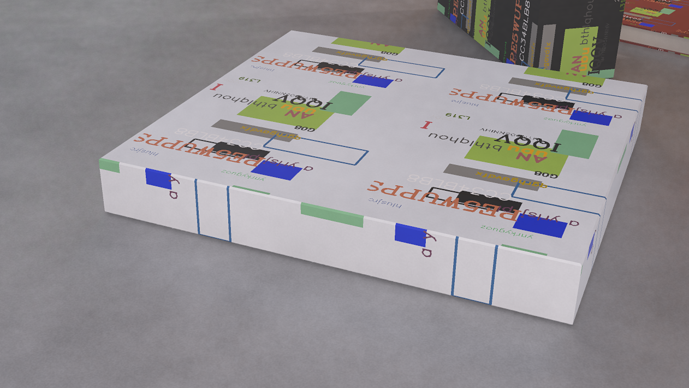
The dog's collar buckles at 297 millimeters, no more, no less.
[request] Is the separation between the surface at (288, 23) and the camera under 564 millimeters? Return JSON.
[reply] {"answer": false}
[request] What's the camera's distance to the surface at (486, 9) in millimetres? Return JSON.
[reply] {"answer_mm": 637}
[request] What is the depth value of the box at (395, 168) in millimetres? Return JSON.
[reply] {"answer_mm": 422}
